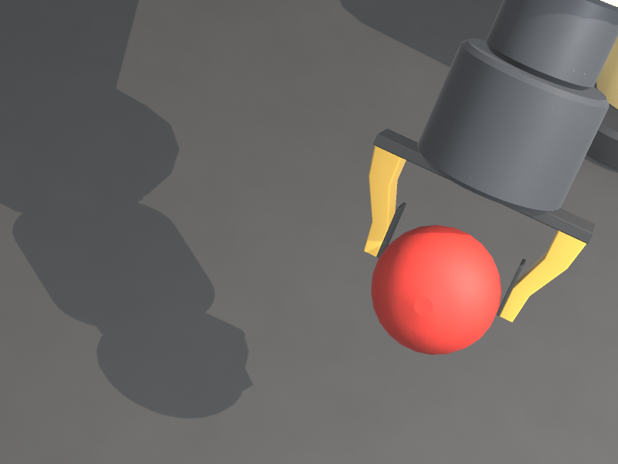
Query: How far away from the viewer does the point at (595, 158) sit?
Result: 921 mm.
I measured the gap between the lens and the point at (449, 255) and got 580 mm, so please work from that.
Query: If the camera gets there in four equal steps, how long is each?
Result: 145 mm.
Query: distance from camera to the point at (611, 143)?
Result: 900 mm.
